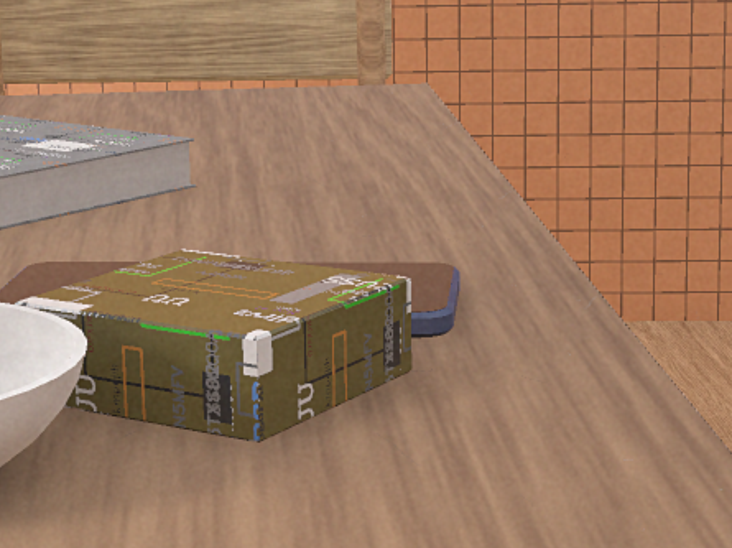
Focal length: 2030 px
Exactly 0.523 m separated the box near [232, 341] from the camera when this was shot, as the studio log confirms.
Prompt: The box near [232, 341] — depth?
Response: 0.523 m

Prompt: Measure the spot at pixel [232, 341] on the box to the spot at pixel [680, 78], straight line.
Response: 2.722 m

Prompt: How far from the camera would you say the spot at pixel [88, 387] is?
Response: 0.553 m

